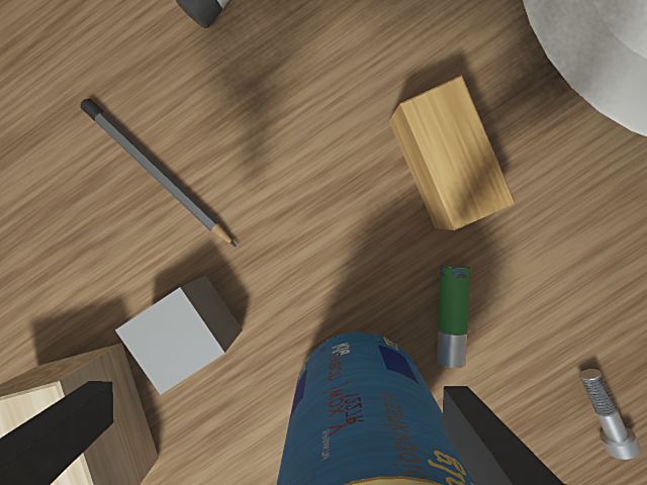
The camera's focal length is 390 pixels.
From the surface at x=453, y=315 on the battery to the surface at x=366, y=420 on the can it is 93 mm.
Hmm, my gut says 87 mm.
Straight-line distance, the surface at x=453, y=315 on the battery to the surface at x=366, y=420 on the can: 93 mm.
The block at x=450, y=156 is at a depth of 168 mm.
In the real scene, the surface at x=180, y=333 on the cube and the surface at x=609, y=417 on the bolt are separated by 213 mm, point to point.
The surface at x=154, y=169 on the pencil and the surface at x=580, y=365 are 243 mm apart.
